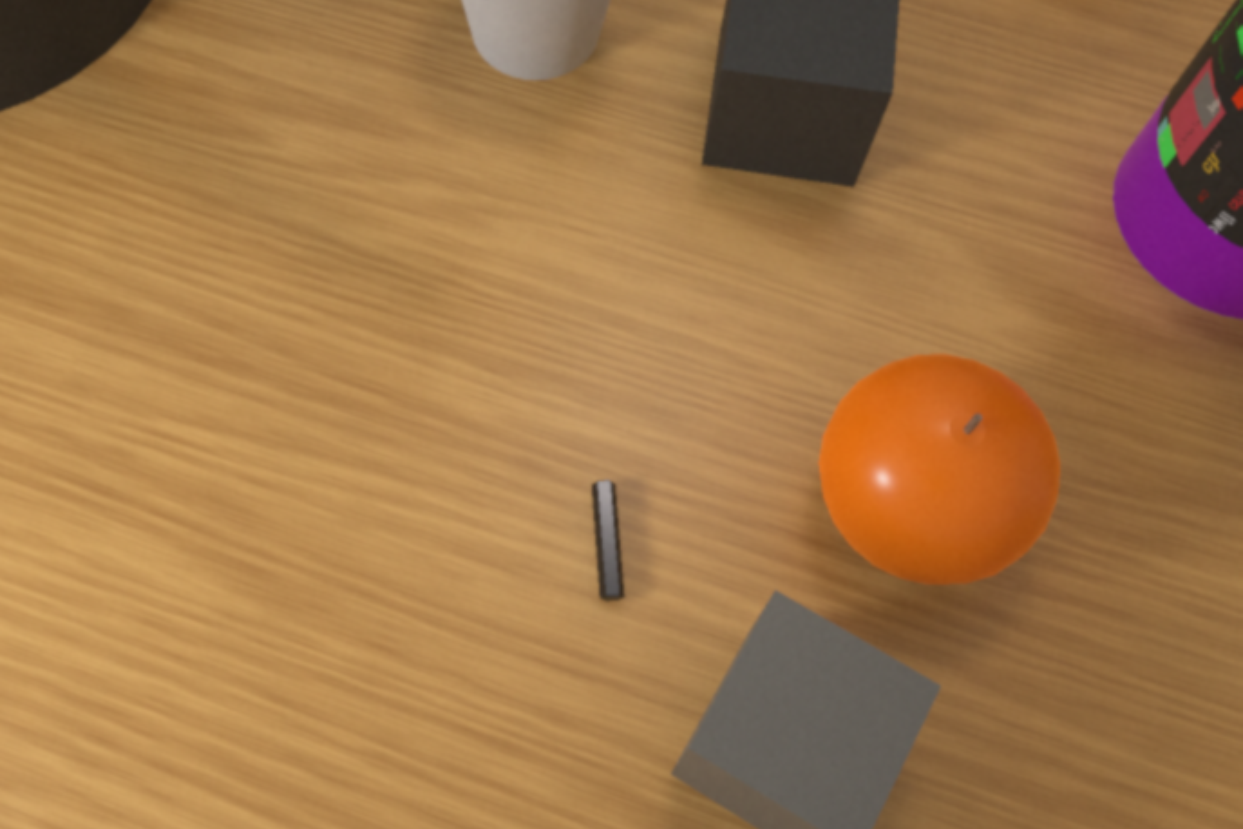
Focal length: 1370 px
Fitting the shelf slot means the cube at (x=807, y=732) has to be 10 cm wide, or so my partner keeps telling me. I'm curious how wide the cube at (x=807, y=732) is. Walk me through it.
Depth ≈ 37.7 cm
Edges: (720, 684), (893, 783)
Size in the image = sqrt((893 - 720)^2 + (783 - 684)^2) = 199 px
Actual size = depth * size in the image / focal length = 37.7 * 199 / 1370 = 5.5 cm
